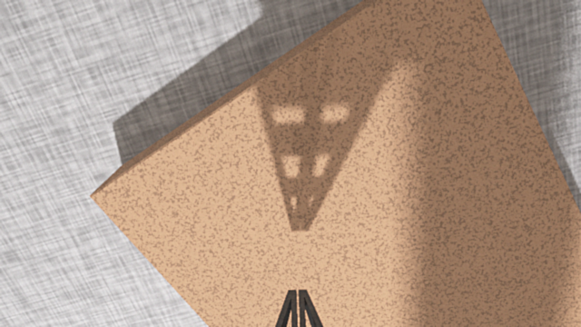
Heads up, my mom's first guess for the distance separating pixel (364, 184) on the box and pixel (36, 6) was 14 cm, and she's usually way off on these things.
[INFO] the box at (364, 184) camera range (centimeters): 18
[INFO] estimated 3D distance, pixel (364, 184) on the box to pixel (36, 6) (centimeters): 17
